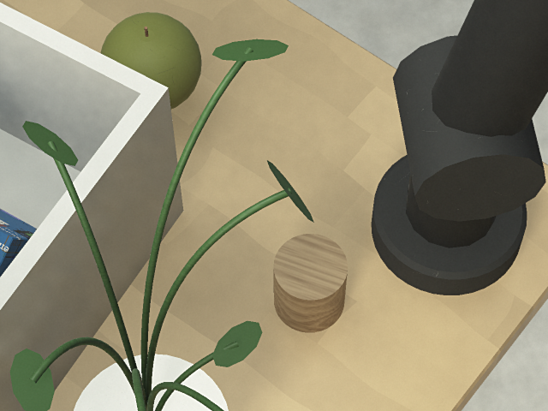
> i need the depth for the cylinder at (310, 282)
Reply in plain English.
About 1004 mm.
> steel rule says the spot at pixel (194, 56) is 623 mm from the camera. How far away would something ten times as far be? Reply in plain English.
That would be 6230 mm.
